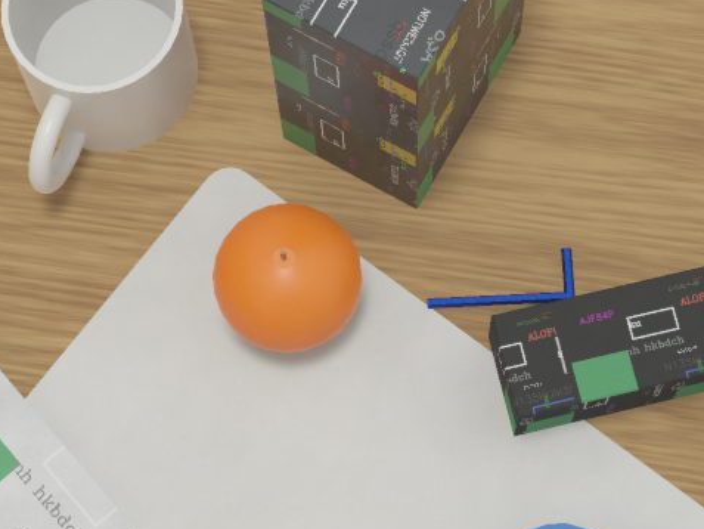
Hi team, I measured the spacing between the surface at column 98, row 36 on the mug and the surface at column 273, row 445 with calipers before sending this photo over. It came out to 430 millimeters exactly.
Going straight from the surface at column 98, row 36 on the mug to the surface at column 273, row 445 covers 430 millimeters.
